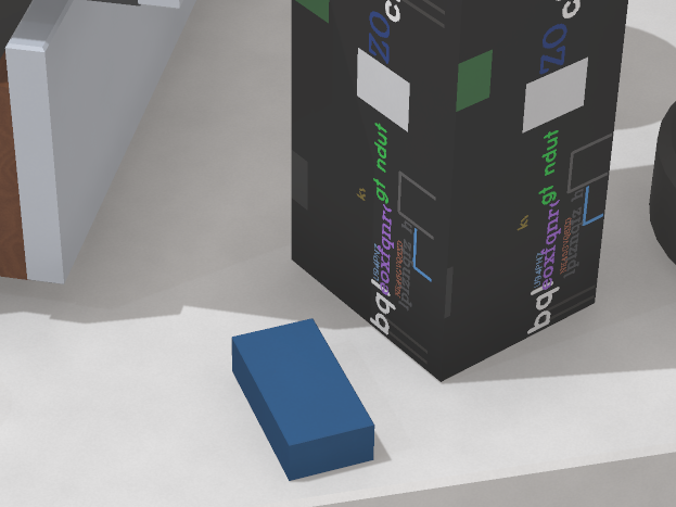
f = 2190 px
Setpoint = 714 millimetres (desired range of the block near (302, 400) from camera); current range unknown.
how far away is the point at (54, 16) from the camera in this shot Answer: 645 millimetres.
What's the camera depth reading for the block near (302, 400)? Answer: 645 millimetres.
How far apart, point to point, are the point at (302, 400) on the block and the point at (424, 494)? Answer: 45 millimetres.
